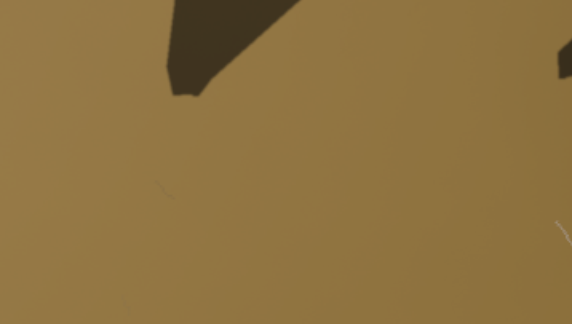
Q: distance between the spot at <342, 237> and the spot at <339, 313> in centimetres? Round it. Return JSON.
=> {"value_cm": 2}
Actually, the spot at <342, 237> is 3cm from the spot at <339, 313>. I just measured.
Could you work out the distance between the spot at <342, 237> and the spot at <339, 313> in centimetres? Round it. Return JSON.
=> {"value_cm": 3}
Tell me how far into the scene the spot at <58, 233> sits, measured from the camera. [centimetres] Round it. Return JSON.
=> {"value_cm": 31}
